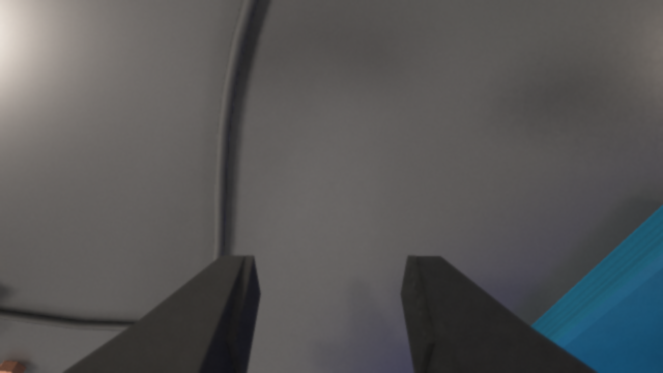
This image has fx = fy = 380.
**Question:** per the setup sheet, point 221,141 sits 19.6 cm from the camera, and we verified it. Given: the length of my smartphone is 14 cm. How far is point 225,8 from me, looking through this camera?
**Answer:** 16.5 cm

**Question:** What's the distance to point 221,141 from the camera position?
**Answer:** 19.6 cm

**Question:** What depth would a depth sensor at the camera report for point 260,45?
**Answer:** 17.5 cm

